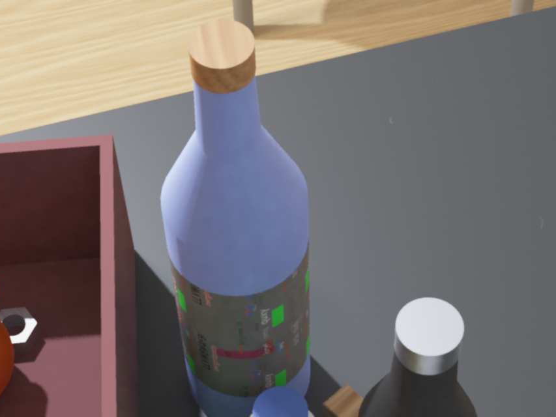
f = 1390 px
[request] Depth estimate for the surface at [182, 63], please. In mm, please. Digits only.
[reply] 1946
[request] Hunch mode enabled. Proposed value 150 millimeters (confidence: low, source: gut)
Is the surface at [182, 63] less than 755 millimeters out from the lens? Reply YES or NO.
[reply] NO
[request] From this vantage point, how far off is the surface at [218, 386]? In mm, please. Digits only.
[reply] 808
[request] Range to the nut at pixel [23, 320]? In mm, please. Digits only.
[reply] 878
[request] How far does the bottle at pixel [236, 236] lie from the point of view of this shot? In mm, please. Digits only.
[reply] 688
